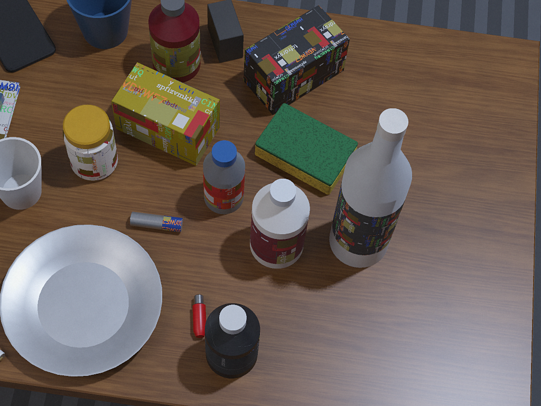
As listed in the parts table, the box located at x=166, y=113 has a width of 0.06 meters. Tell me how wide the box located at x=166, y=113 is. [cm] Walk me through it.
Actual span ≈ 6.0 cm (given)
No estimate is needed, so the answer is 6.0 cm.
